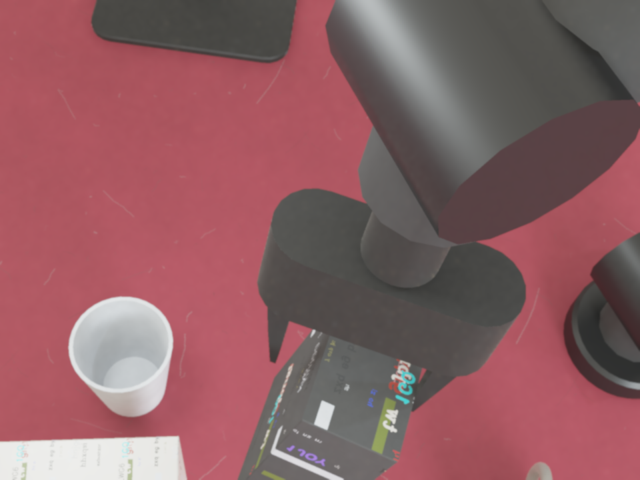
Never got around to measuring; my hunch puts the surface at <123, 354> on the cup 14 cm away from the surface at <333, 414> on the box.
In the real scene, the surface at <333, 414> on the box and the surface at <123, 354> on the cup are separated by 36.6 cm, point to point.
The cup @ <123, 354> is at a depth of 89.5 cm.
